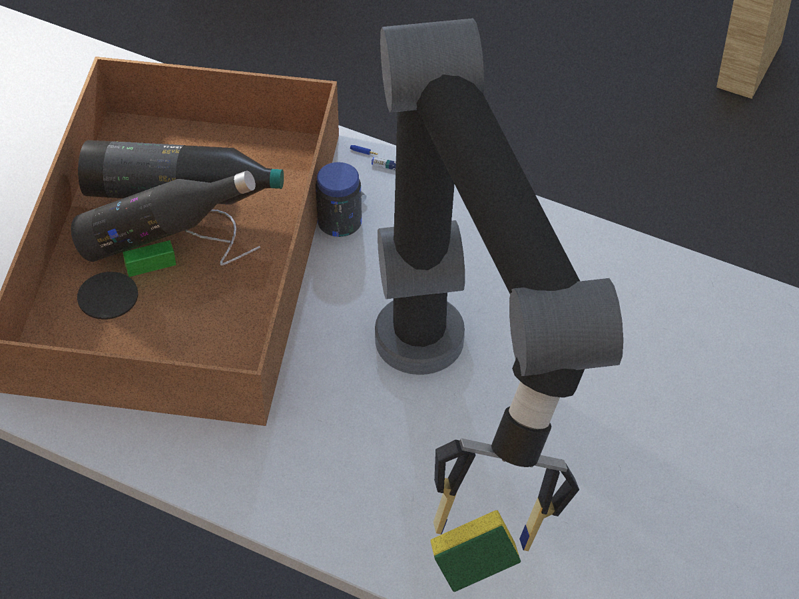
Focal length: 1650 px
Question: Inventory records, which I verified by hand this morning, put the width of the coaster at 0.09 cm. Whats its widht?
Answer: Roughly 0.09 meters. The 0.09 cm figure must have the wrong number or unit.

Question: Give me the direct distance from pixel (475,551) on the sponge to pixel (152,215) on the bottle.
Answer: 0.78 meters

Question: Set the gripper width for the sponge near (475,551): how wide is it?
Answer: 0.09 meters

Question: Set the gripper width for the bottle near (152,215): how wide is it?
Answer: 0.07 meters

